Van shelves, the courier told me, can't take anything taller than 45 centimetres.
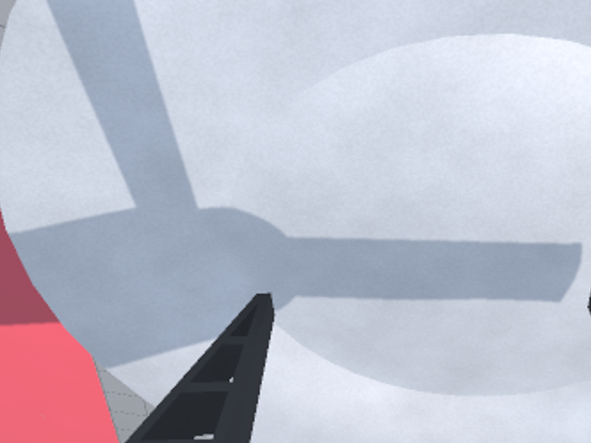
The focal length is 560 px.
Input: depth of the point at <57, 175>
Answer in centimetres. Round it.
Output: About 15 centimetres.
